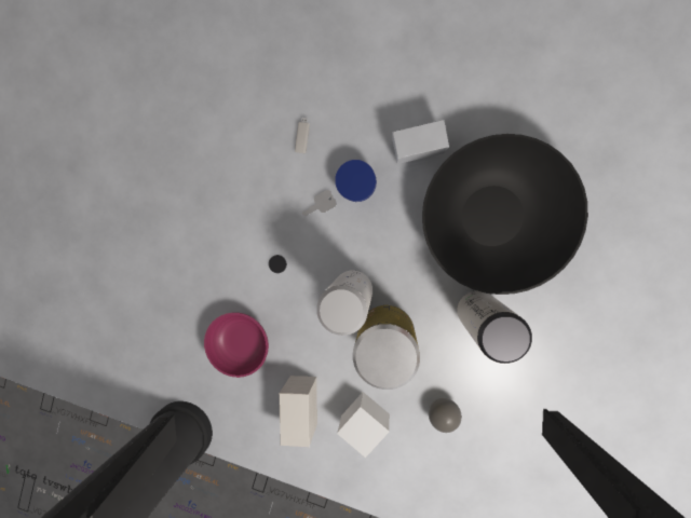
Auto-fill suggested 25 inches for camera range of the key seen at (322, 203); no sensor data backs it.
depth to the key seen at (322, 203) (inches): 21.2
